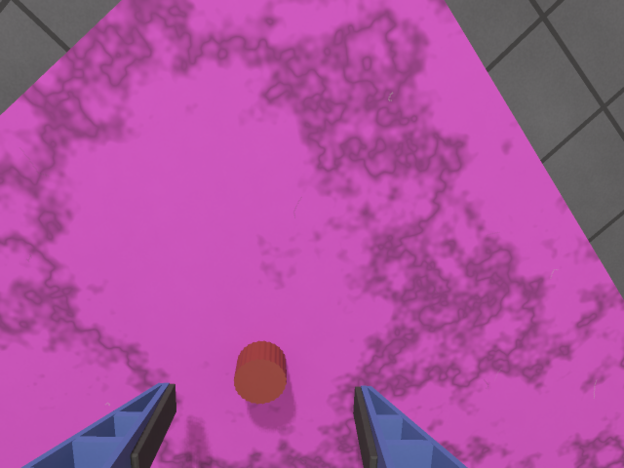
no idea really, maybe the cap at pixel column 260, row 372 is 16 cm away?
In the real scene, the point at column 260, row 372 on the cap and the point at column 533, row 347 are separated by 10.9 cm, point to point.
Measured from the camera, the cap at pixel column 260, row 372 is 14.1 cm away.
